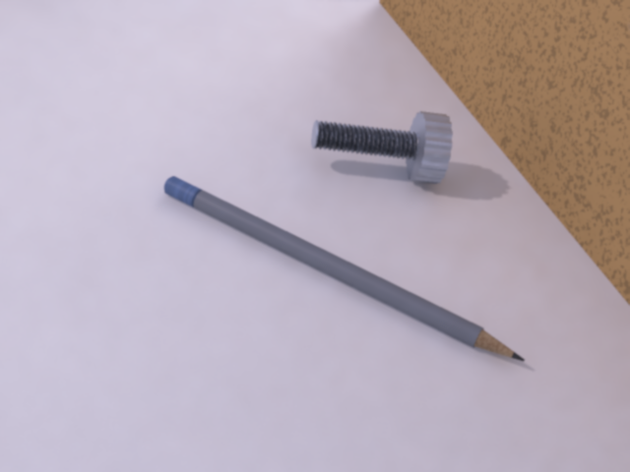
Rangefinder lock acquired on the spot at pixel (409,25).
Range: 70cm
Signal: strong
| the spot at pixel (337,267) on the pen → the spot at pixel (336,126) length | 10cm. |
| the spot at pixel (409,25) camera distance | 70cm. |
